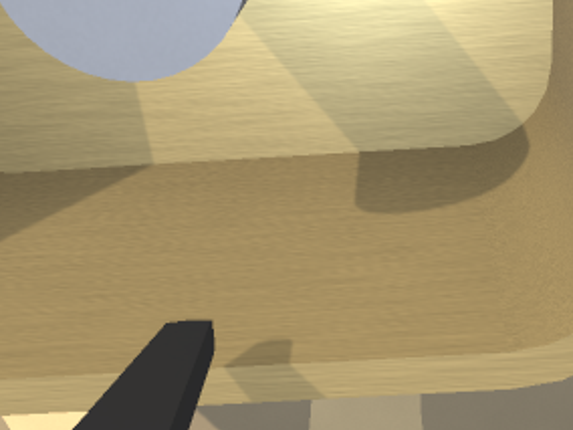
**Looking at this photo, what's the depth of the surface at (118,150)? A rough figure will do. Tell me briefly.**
21 cm from the camera.

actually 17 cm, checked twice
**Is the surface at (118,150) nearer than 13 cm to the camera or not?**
no

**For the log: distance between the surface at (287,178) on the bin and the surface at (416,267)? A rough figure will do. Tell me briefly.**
4 cm

